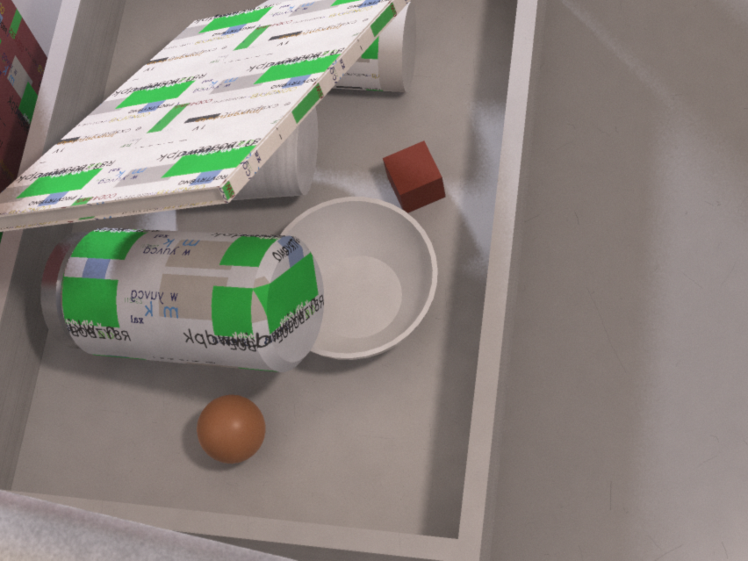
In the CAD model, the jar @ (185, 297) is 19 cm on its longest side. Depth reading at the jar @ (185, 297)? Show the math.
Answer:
True size: about 19.0 cm, as given
Endpoints: (40, 292), (323, 305)
Apparent size = sqrt((323 - 40)^2 + (305 - 292)^2) = 283 px
Focal length: about 1480 px
Distance from the camera = focal length * true size / apparent size = 1480 * 19.0 / 283 = 99.4 cm
